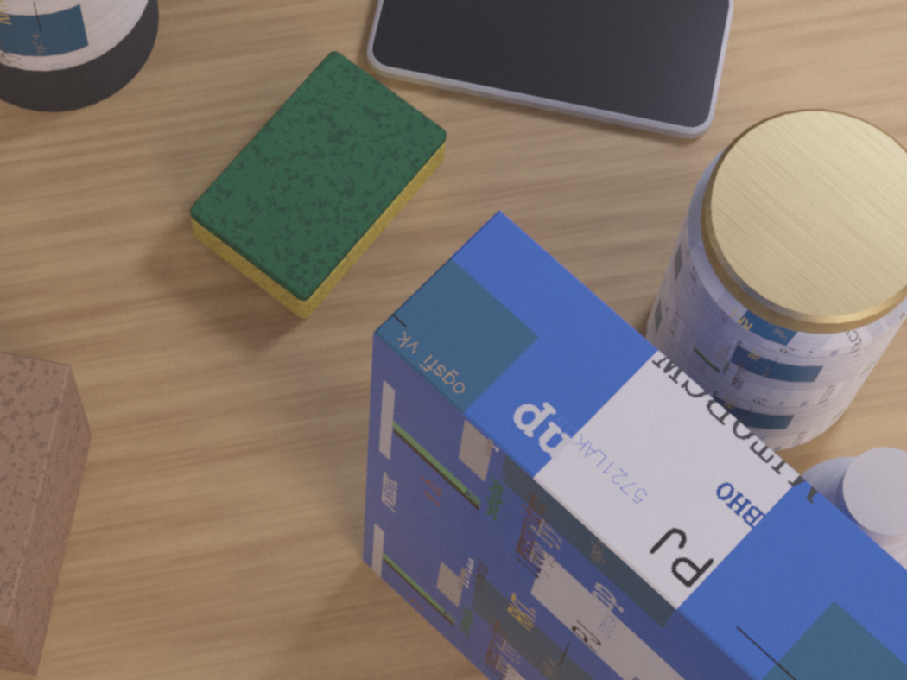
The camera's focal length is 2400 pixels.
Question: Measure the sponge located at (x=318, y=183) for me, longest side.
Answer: 0.098 meters

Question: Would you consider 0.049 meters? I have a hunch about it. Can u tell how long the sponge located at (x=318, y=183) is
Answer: 0.098 meters

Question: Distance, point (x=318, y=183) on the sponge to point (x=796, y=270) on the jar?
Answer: 0.224 meters

